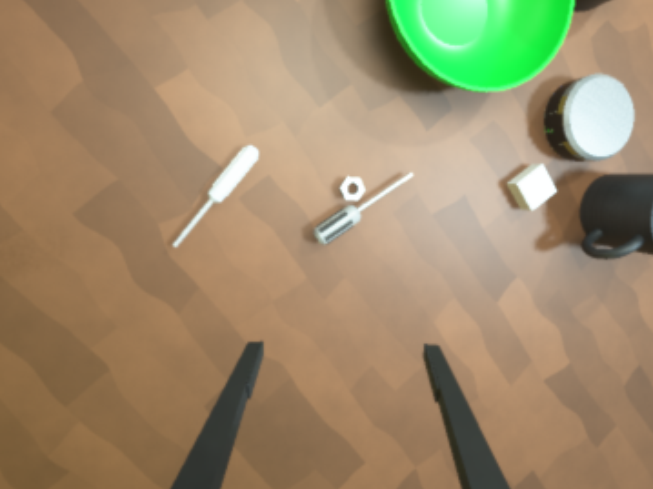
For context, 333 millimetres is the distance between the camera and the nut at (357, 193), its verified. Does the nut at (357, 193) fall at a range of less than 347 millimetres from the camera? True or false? True.
